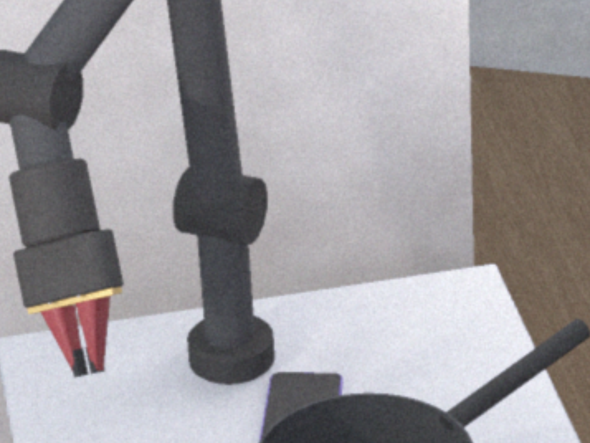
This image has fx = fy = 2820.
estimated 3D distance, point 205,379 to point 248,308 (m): 0.09
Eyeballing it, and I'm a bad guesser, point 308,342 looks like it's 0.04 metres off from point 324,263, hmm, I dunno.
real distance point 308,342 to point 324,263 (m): 0.25
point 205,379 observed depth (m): 2.85
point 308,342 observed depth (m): 2.9
